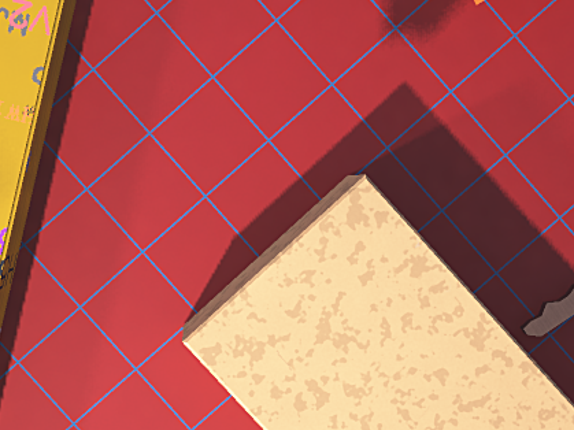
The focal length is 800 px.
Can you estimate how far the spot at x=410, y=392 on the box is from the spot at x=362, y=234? 4.3 cm
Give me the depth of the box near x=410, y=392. 21.4 cm
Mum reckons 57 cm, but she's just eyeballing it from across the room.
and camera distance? 21.4 cm
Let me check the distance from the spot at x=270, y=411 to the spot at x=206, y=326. 2.8 cm
